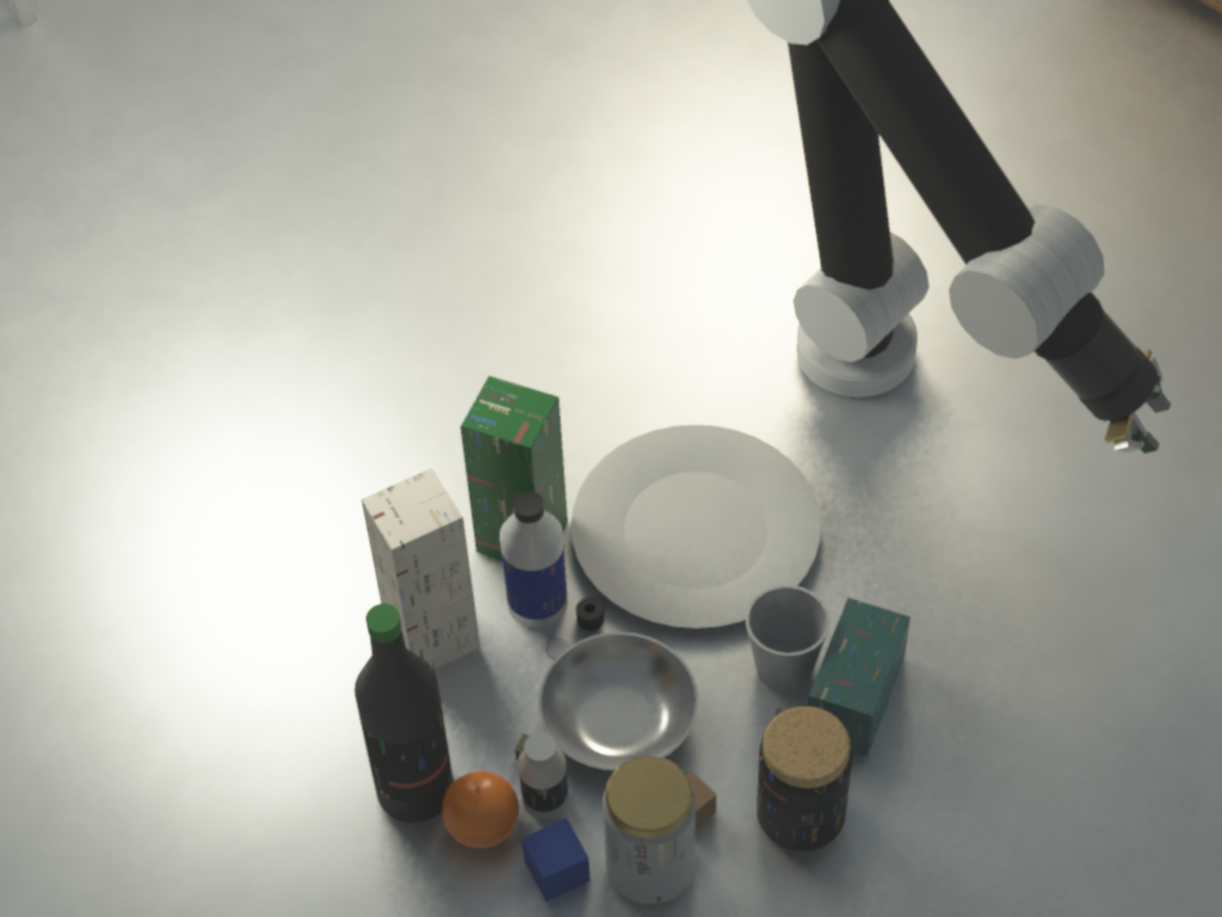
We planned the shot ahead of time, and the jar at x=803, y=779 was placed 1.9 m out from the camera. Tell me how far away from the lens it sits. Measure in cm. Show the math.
Depth ≈ 190.0 cm (from the question)
So the depth is 190.0 cm.
